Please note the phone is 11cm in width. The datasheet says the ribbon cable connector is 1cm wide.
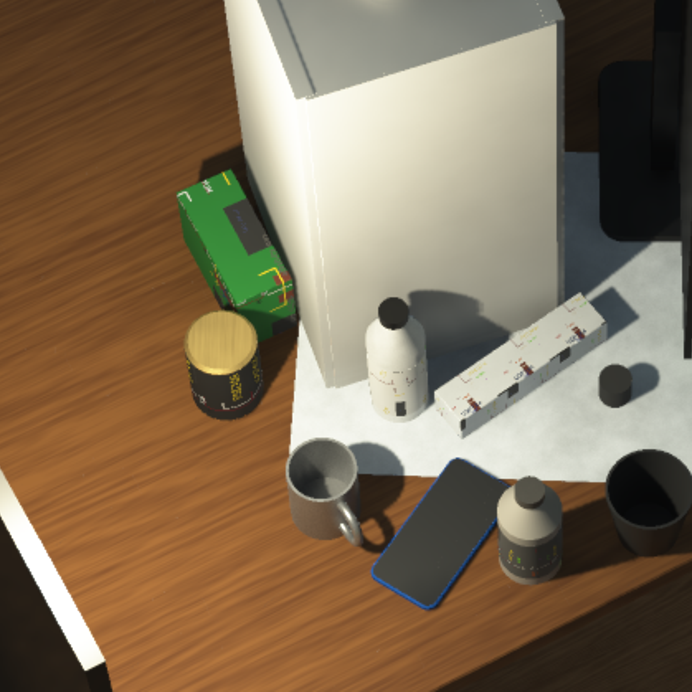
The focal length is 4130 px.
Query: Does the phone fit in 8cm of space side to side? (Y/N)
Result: N.
